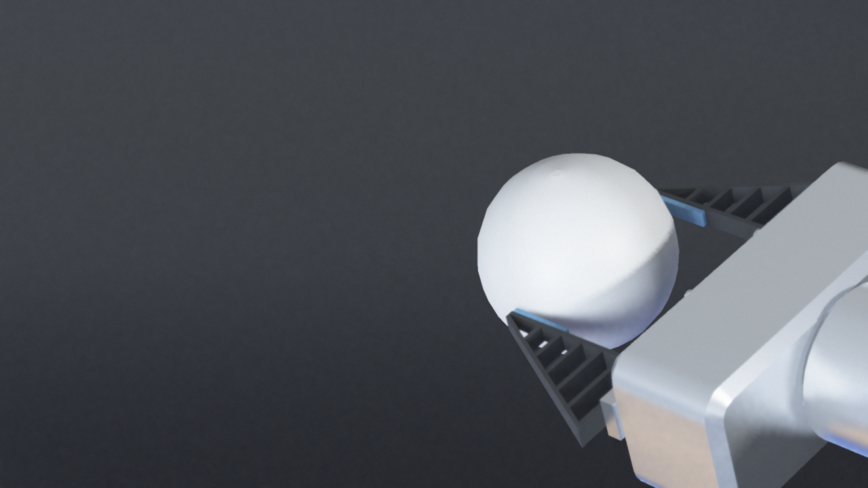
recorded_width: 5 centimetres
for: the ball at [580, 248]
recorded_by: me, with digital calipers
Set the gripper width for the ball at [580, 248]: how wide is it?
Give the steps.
Physical size = 5.0 cm (from the question)
There's nothing to calculate: the width is 5.0 cm.
